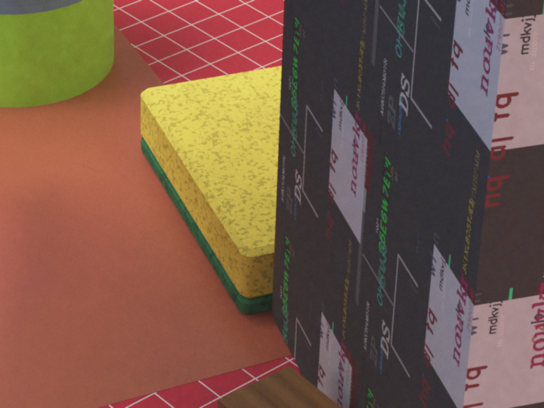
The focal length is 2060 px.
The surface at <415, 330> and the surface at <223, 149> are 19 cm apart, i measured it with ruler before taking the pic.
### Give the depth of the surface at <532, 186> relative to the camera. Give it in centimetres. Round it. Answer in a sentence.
It's 48 cm away.

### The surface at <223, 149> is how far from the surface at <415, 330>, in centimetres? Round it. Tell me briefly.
19 cm

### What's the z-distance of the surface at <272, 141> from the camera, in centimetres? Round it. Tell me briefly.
Depth: 72 cm.

